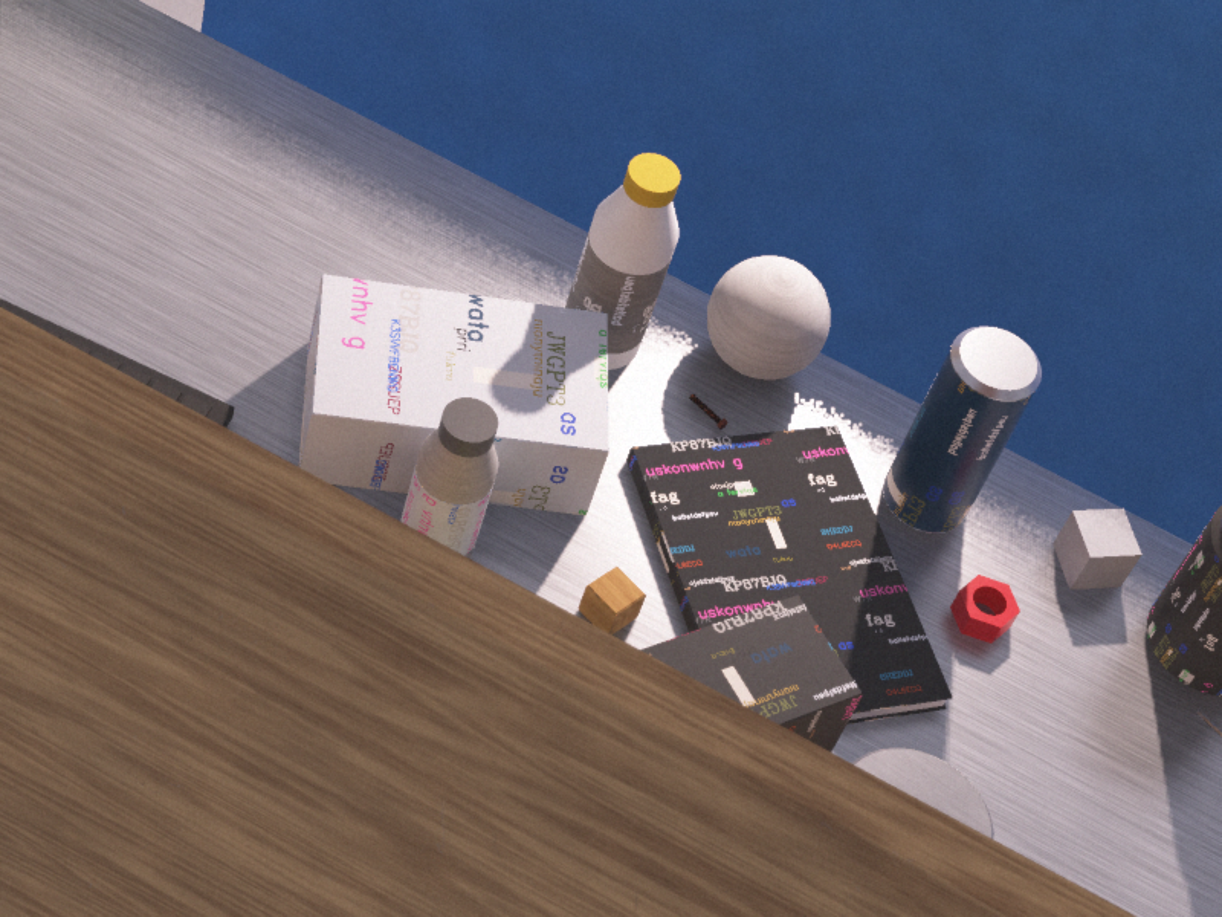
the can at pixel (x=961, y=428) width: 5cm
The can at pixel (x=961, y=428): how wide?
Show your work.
Physical span ≈ 5.0 cm (as stated)
Answer: 5.0 cm
